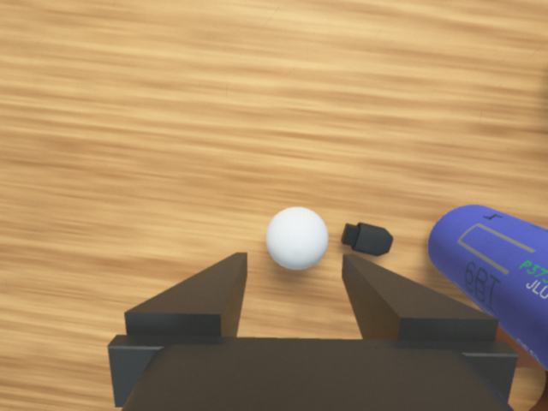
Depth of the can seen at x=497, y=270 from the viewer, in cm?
13.9 centimetres.
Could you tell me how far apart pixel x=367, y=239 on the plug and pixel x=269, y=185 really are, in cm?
7.5 centimetres.
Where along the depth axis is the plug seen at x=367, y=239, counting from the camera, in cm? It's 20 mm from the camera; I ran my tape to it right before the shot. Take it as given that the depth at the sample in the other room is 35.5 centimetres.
Roughly 19.7 centimetres. The 20 mm figure must have the wrong number or unit.
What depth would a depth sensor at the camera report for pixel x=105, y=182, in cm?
21 centimetres.
